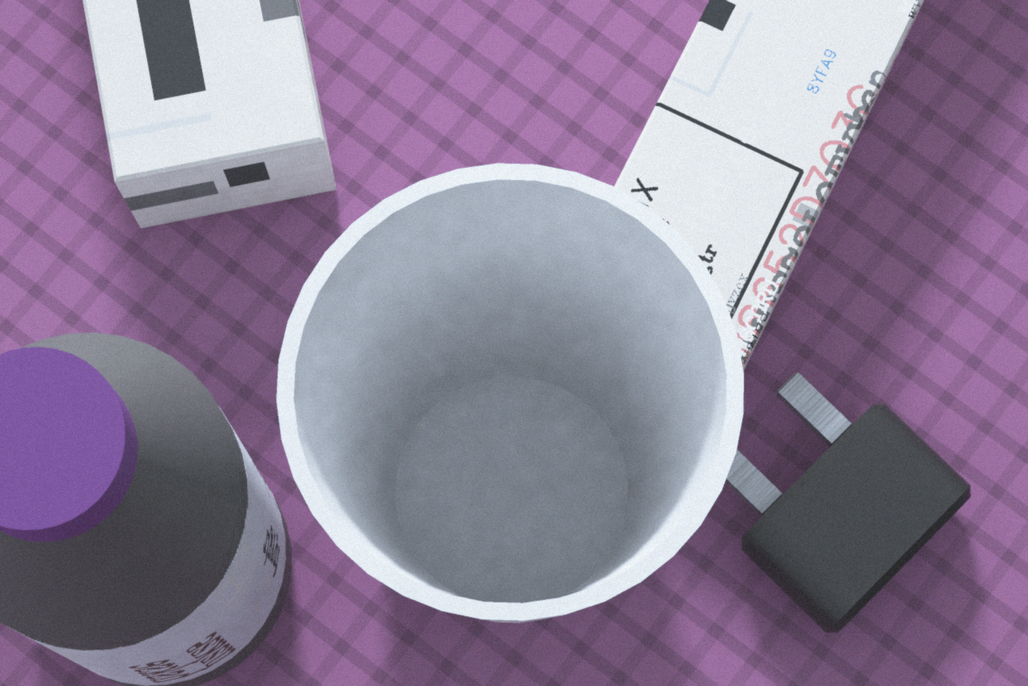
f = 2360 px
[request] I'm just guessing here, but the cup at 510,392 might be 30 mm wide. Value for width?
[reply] Approximately 82 mm.
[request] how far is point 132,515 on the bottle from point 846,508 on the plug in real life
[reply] It's about 173 mm.
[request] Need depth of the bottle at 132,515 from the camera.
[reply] Looks like 398 mm.
